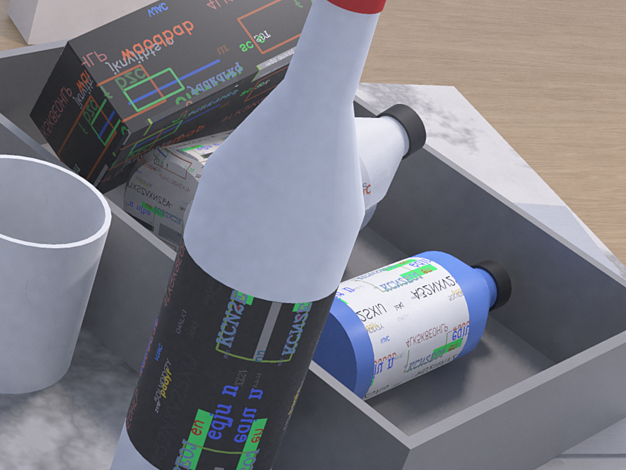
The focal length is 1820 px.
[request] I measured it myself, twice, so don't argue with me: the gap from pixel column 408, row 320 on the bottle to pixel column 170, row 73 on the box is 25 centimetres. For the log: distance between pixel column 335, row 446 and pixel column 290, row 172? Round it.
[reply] ~23 centimetres.
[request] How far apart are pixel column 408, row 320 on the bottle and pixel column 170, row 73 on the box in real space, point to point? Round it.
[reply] 25 centimetres.
